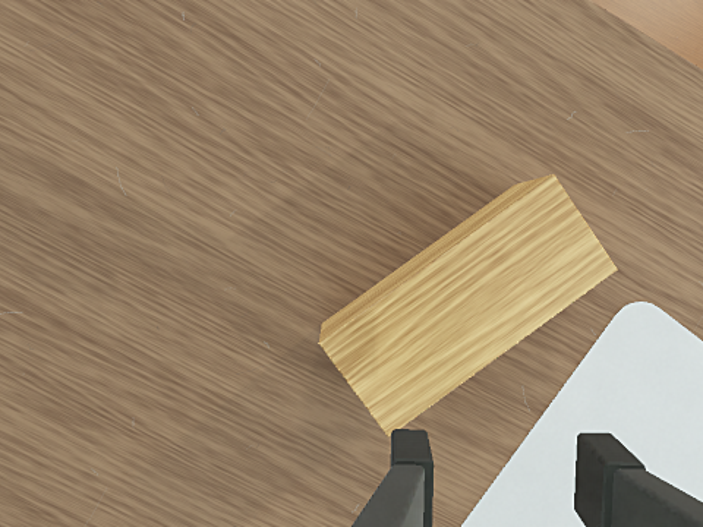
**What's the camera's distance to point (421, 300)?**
The distance from the camera to point (421, 300) is 19.4 centimetres.

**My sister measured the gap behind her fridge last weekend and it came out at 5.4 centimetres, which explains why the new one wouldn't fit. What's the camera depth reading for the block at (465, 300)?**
The range from the camera to the block at (465, 300) is 19.5 centimetres.

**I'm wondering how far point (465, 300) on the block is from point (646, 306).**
A straight line from point (465, 300) on the block to point (646, 306) would be 10.1 centimetres long.

